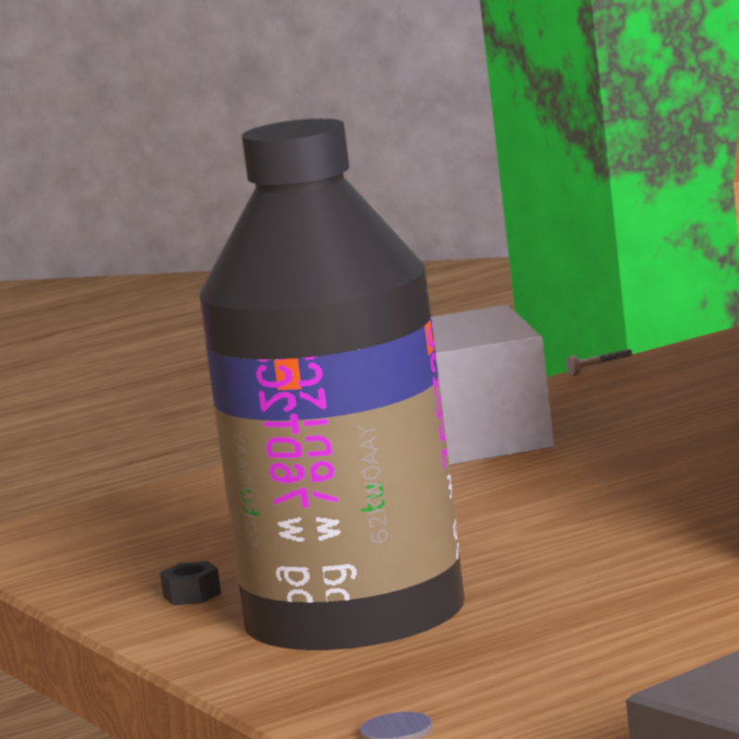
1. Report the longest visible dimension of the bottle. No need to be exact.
15 cm.
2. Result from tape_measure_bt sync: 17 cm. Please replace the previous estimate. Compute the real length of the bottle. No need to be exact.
17 cm.
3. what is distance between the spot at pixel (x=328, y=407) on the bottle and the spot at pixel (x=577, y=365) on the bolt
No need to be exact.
32 cm.
